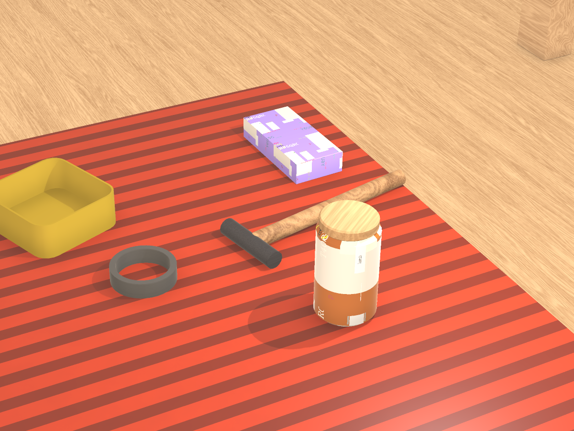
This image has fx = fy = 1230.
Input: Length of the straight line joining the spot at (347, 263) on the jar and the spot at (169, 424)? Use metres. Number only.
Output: 0.3
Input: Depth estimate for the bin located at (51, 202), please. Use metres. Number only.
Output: 1.87
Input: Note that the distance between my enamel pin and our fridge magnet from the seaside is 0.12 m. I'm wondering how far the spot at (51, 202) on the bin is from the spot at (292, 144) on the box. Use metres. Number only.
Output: 0.39
